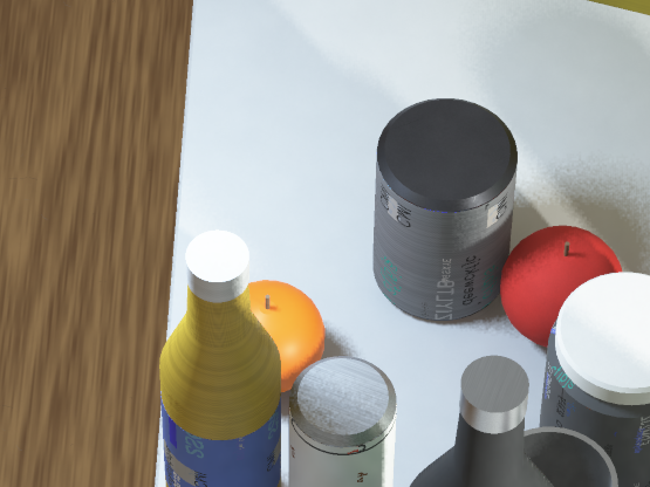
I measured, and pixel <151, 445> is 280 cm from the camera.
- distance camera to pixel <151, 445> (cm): 280
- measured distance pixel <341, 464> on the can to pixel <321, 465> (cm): 1
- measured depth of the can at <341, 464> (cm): 176
